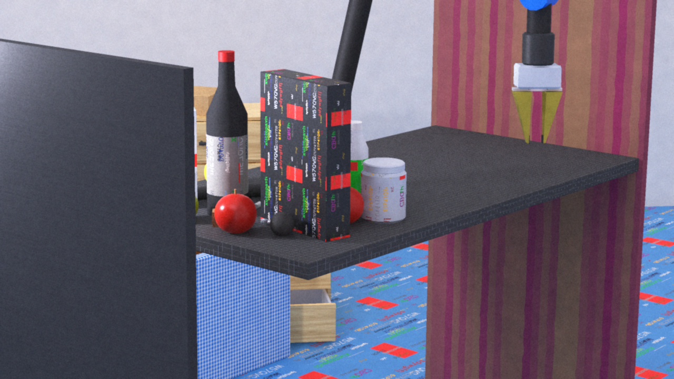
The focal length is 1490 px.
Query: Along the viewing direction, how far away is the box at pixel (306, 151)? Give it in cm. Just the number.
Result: 258
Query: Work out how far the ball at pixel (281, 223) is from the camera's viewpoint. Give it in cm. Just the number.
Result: 258
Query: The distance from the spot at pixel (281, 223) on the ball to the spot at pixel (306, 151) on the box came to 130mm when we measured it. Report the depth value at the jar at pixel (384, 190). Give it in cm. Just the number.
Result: 263
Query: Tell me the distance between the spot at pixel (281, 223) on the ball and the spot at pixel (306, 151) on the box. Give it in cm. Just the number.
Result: 13
